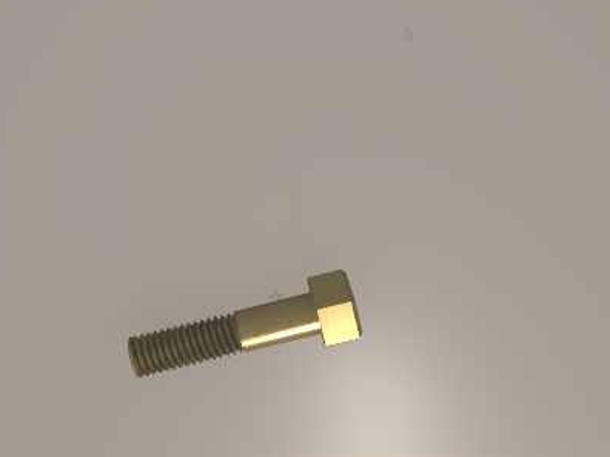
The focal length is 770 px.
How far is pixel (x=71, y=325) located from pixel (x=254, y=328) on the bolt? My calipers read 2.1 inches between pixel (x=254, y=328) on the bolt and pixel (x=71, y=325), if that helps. 2.1 inches
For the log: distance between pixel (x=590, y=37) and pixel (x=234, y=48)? about 3.5 inches
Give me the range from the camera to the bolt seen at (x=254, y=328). about 8 inches
